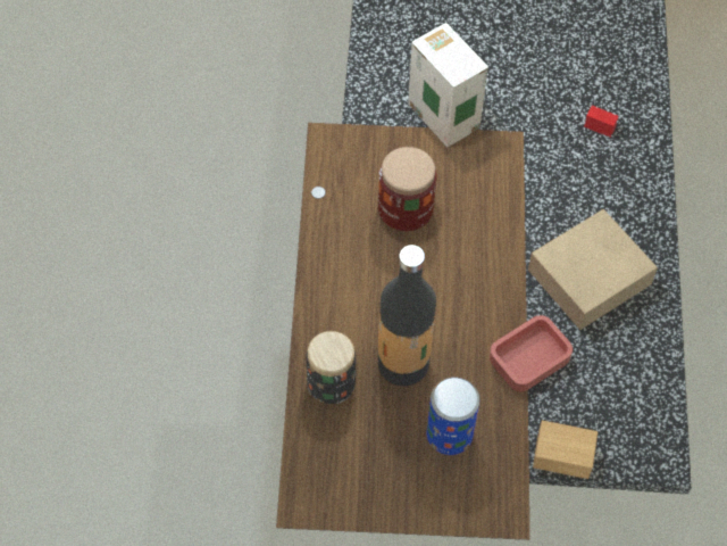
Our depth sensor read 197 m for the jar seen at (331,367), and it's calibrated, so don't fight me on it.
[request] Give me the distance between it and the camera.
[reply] Roughly 197 cm. The 197 m figure must have the wrong number or unit.
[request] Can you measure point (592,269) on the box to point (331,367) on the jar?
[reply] 43 cm
